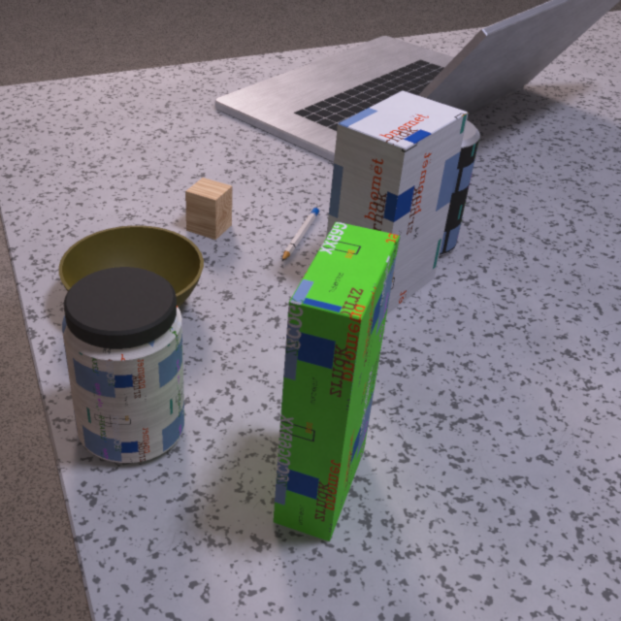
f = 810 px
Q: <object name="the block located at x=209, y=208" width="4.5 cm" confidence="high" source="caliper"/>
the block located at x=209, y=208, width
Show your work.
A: True size: about 4.5 cm (as stated)
No estimate is needed, so the answer is 4.5 cm.
